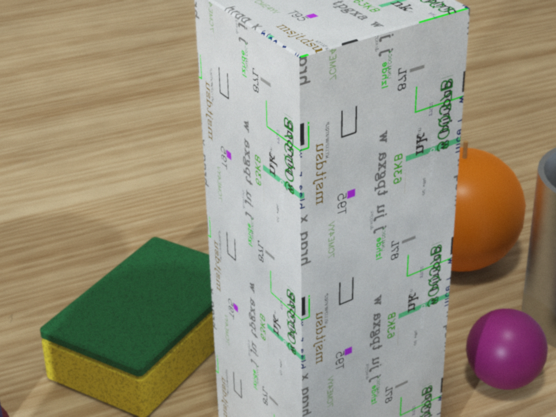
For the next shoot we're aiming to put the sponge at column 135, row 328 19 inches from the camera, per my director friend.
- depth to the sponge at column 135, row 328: 23 inches
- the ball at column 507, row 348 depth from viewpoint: 22.3 inches
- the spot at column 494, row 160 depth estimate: 25.8 inches
